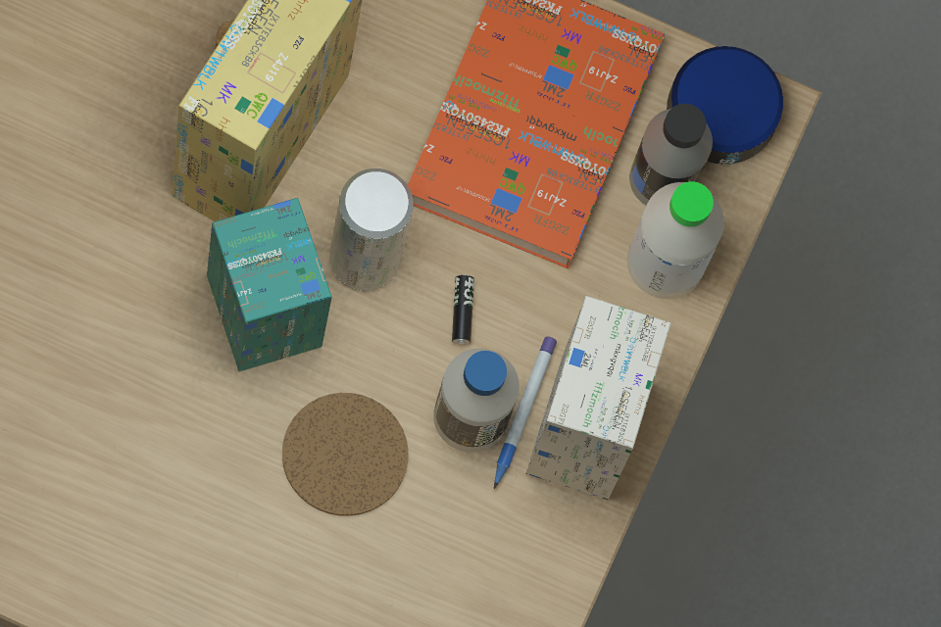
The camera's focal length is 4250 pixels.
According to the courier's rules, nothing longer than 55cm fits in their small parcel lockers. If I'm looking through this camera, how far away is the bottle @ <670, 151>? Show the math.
True span ≈ 5.0 cm
Endpoints: (640, 143), (703, 168)
Apparent span = sqrt((703 - 640)^2 + (168 - 143)^2) = 68 px
Depth = focal length * true span / apparent span = 4250 * 5.0 / 68 = 312.5 cm
